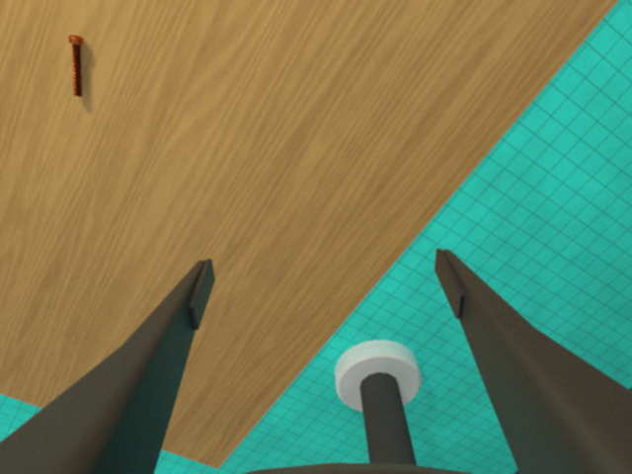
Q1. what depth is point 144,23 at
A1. That's 32.3 centimetres.

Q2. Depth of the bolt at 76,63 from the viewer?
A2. It's roughly 32.9 centimetres from the lens.

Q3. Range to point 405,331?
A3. About 47.3 centimetres.

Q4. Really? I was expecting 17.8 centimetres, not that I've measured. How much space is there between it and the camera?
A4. I'd say 47.3 centimetres.

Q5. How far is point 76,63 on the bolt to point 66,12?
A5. 3.3 centimetres or so.

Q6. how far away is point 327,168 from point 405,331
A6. Approximately 19.7 centimetres.

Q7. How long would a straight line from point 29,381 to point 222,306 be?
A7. 23.7 centimetres or so.

